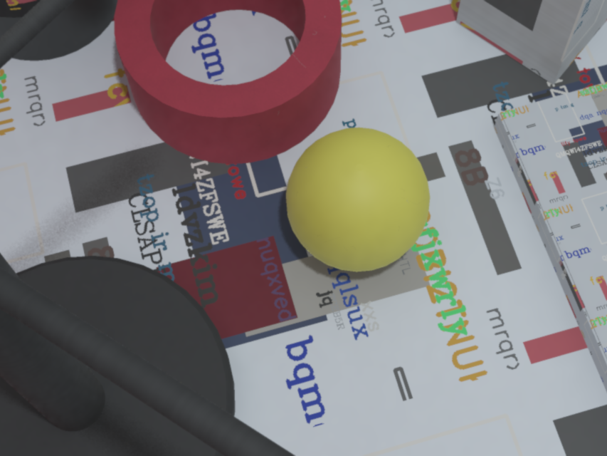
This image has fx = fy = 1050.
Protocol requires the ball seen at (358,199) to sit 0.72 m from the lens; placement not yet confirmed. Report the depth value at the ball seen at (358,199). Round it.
~0.45 m.

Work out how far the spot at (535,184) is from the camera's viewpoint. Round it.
~0.51 m.

